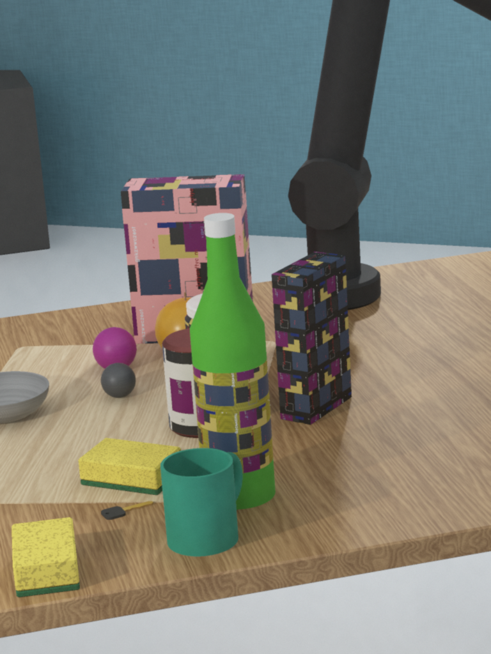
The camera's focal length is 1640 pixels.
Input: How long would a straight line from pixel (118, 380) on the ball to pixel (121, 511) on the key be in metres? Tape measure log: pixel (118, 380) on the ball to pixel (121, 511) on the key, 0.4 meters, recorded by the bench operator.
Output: 0.4 meters
